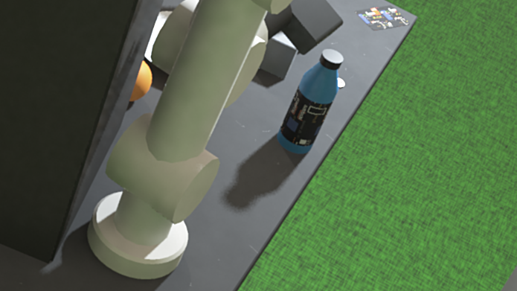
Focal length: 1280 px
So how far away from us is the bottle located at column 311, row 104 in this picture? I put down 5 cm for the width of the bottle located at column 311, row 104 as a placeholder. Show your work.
Actual size ≈ 5.1 cm
Endpoints: (295, 93), (329, 108)
Apparent size = √((329 − 295)² + (108 − 93)²) = 37 px
Depth = focal length × actual size / apparent size = 1280 × 5.1 / 37 = 176.4 cm
